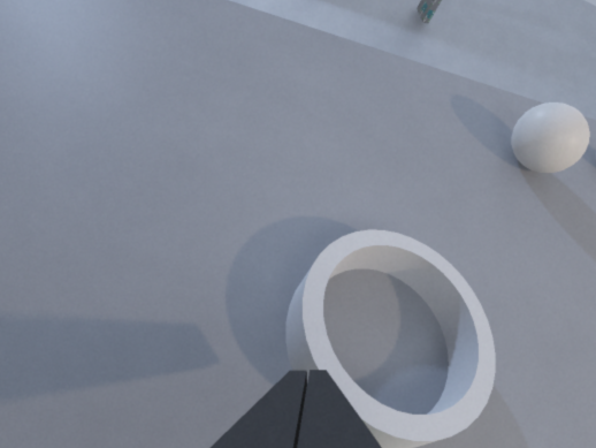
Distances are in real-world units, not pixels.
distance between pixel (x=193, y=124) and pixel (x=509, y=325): 0.213 m
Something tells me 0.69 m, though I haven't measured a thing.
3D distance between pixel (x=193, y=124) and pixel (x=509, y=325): 0.213 m
